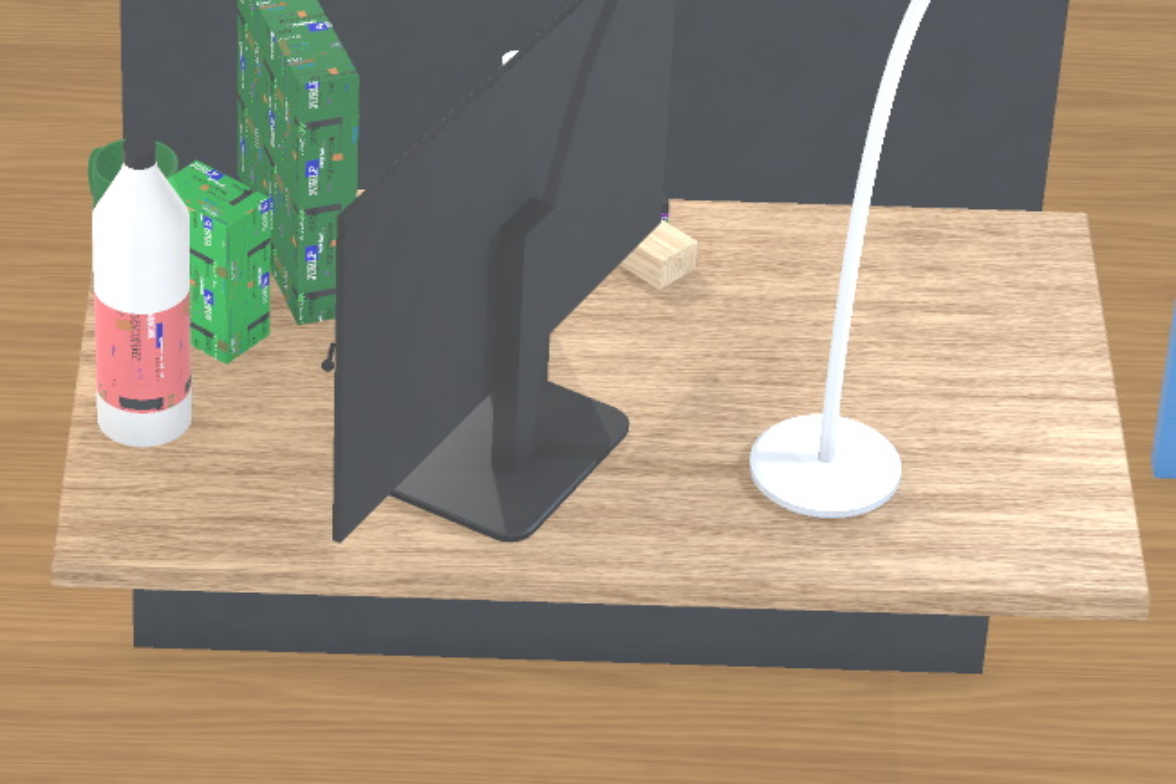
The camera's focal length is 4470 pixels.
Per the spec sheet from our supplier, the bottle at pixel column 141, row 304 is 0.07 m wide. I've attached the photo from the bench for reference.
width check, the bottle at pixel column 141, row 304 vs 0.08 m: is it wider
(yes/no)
No
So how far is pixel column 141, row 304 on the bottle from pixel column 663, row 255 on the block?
Roughly 0.47 m
